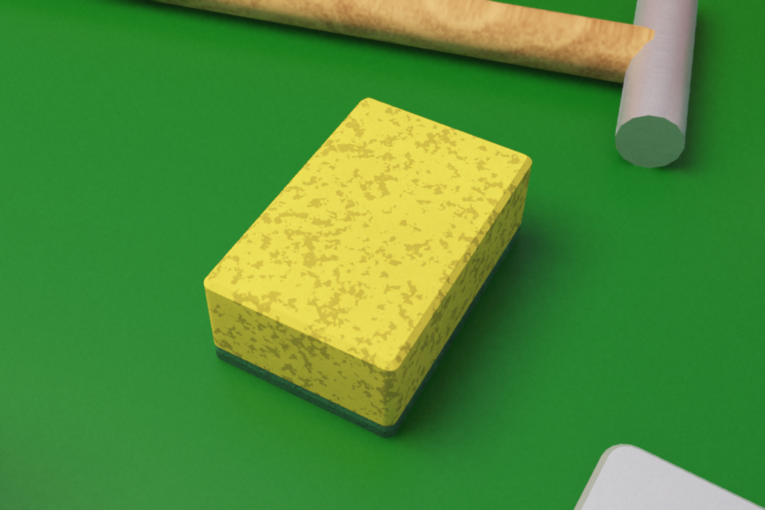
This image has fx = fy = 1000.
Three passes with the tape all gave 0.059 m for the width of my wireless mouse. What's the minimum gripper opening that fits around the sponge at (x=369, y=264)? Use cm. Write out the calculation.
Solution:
Depth ≈ 33.9 cm
Edges: (276, 197), (468, 316)
Apparent size = √((468 − 276)² + (316 − 197)²) = 226 px
True size = depth × apparent size ÷ focal length = 33.9 × 226 ÷ 1000 = 7.7 cm
